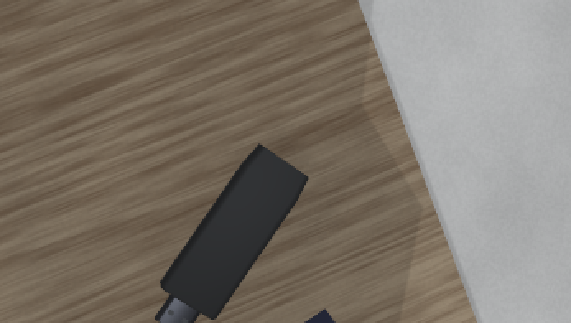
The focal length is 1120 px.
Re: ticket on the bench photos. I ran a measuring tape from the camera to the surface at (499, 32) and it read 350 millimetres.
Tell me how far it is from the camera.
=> 350 millimetres
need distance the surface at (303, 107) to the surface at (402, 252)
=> 55 millimetres
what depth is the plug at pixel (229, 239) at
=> 335 millimetres
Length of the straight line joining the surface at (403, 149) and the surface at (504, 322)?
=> 68 millimetres
